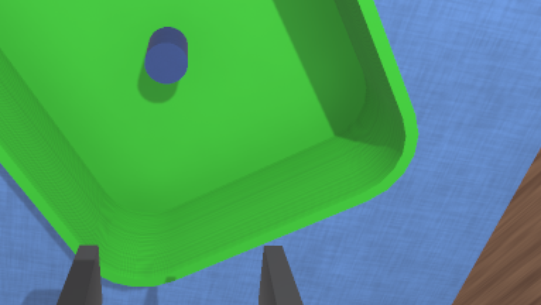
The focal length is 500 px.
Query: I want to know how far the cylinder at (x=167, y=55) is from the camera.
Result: 266 mm or so.
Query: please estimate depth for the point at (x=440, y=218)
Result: Its depth is about 395 mm.
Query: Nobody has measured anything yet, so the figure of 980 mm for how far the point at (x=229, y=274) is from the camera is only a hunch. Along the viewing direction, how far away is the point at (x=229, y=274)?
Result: Somewhere near 396 mm.
